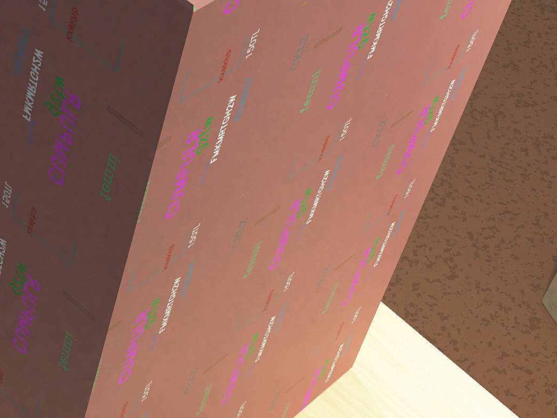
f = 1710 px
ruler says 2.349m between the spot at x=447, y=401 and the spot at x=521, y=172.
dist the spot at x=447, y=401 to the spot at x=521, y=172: 2.349m
